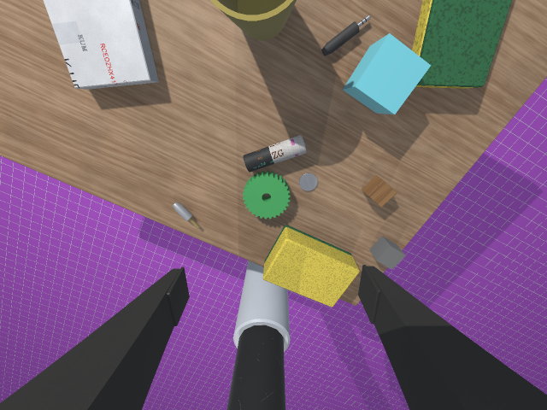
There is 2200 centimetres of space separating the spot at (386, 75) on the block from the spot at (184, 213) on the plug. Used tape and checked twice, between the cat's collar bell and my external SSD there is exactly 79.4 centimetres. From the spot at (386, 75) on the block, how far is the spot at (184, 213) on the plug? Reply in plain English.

About 26.6 centimetres, going by the photo. Is 2200 centimetres a typo?

